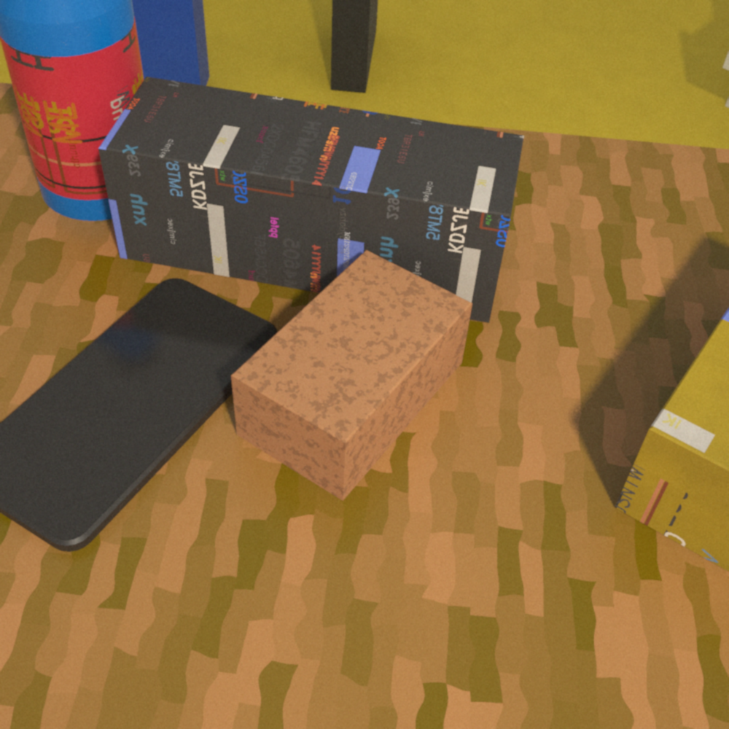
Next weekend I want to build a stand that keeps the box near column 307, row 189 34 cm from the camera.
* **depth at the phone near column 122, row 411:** 44.1 cm.
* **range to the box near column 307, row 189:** 45.8 cm.
